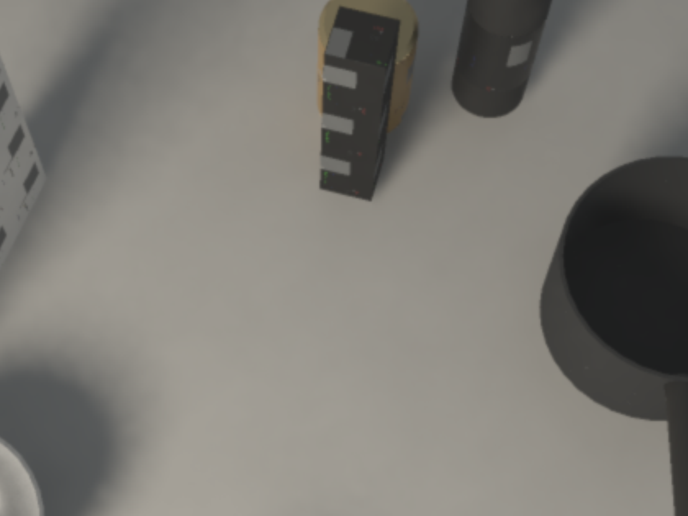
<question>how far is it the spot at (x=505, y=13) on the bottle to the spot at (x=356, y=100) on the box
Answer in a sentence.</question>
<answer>A straight line from the spot at (x=505, y=13) on the bottle to the spot at (x=356, y=100) on the box would be 5.1 inches long.</answer>
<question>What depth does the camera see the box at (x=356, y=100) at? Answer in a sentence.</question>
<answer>The distance between the lens and the box at (x=356, y=100) is 35.7 inches.</answer>
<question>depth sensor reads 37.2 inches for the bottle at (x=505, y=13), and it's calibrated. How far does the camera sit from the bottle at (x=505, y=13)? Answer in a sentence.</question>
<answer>The camera sees the bottle at (x=505, y=13) at a depth of 37.2 inches.</answer>
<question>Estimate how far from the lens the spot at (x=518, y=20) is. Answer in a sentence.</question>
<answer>The spot at (x=518, y=20) sits 37.4 inches from the camera.</answer>
